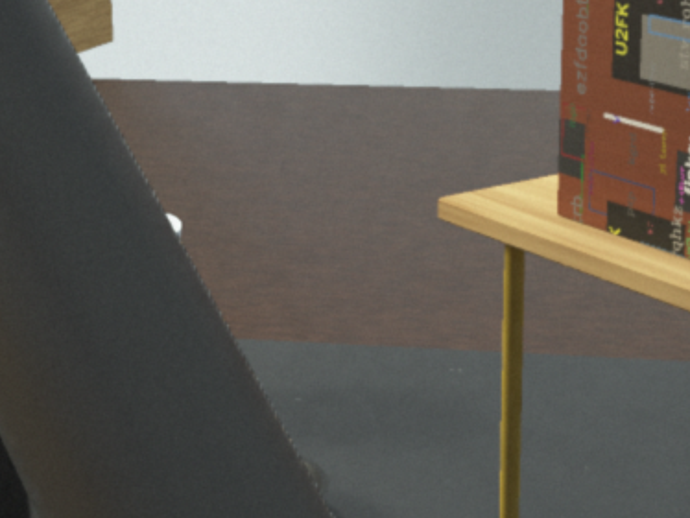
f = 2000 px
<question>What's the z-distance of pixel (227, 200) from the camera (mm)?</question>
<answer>4434</answer>
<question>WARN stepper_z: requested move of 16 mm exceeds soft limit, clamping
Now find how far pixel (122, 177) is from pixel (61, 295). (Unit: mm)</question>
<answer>32</answer>
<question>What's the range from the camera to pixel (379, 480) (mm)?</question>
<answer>963</answer>
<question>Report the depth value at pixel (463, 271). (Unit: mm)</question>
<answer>3922</answer>
